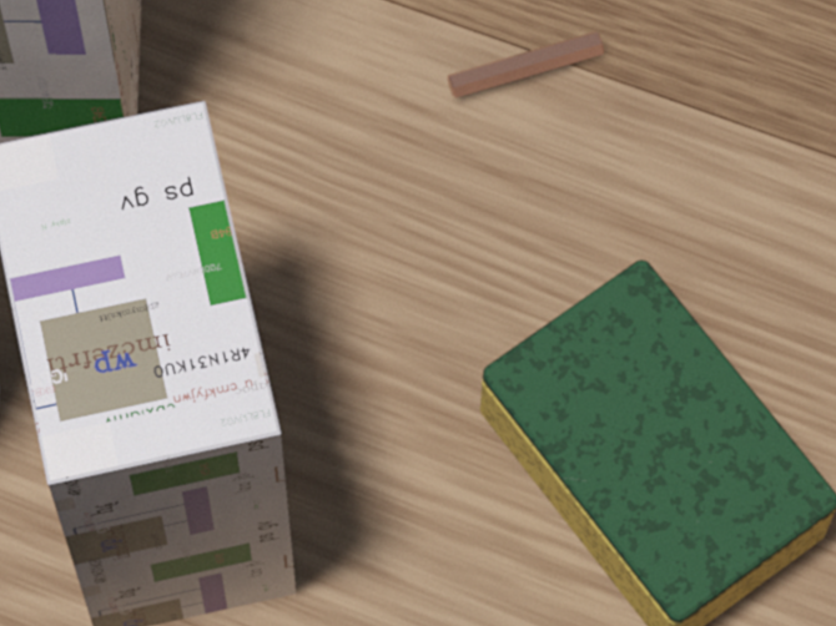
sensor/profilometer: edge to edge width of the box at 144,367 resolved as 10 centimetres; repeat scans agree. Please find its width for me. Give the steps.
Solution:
Real size ≈ 10.0 cm, as given
No estimate is needed, so the answer is 10.0 cm.
